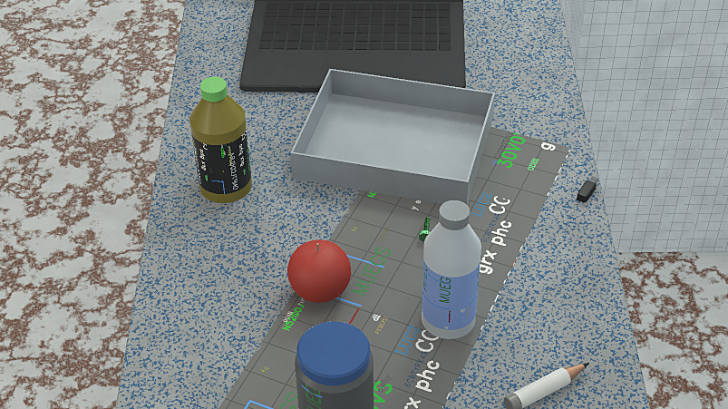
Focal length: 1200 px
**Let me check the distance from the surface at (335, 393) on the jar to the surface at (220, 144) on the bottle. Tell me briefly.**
About 16.1 inches, straight-line.

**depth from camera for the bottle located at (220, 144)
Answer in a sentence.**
I'd say 54.6 inches.

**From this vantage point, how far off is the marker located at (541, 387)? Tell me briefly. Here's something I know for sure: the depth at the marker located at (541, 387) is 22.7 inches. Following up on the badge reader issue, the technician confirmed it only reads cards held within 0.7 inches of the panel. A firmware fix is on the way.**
22.7 inches from the camera.

